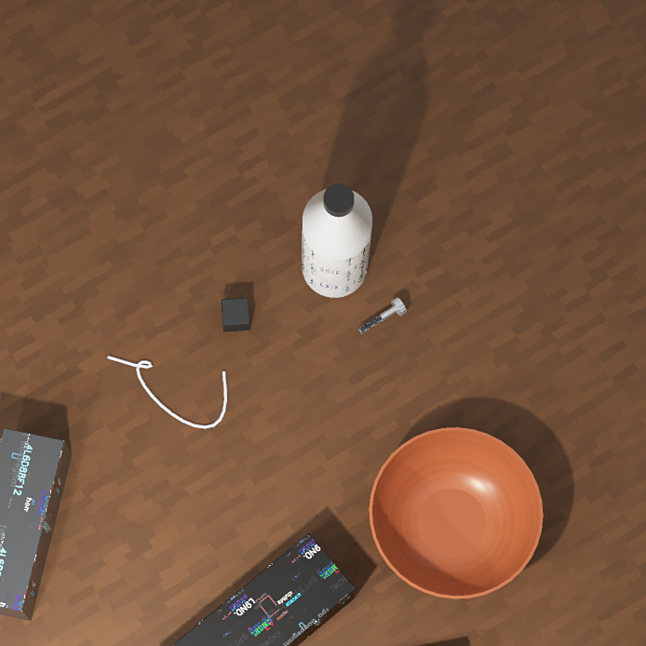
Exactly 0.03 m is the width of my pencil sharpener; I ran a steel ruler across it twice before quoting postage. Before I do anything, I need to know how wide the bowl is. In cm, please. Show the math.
Depth ≈ 206.4 cm
Edge pixels: (370, 512), (542, 512)
Size in the image = 542 - 370 = 172 px
Focal length ≈ 2040 px
Real size = depth × size in the image / focal length = 206.4 × 172 / 2040 = 17.4 cm
